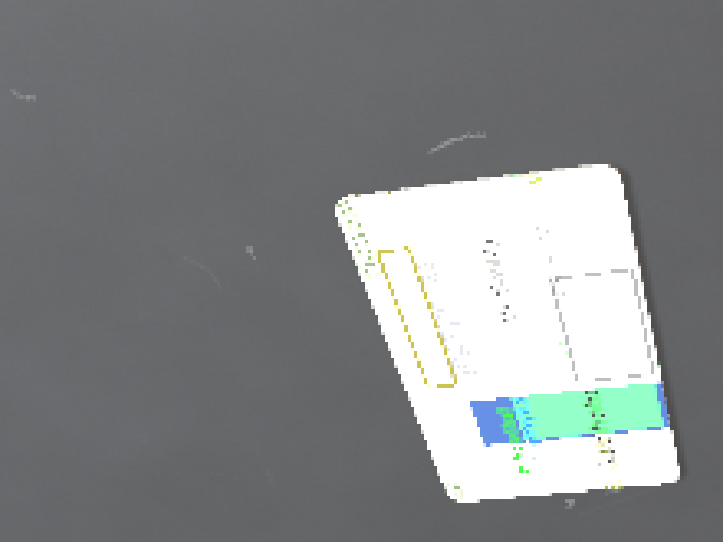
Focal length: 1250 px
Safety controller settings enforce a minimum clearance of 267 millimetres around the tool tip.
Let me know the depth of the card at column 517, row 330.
Around 251 millimetres.
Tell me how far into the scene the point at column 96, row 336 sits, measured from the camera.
Around 275 millimetres.
